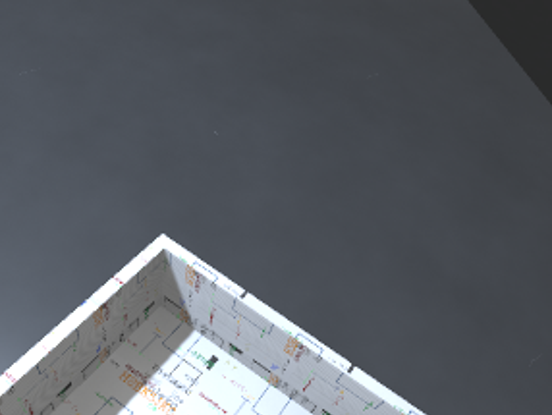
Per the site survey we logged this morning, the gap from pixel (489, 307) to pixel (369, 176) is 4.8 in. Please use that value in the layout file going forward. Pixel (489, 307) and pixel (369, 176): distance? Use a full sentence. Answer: The direct distance between pixel (489, 307) and pixel (369, 176) works out to 4.8 in.
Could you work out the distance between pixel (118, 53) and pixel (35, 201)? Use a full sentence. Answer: The distance from pixel (118, 53) to pixel (35, 201) is 6.1 in.
